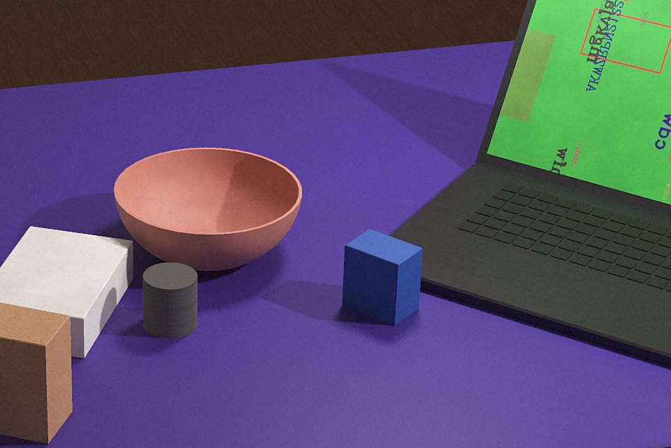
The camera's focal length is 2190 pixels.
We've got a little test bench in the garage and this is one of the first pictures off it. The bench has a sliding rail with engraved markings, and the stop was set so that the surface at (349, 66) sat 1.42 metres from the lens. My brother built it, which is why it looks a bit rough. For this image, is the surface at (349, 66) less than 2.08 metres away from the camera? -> yes
